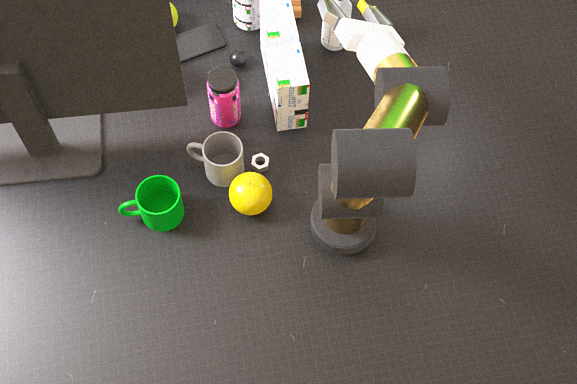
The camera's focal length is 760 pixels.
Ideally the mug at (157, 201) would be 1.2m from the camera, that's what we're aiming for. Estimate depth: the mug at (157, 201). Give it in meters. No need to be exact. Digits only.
1.5
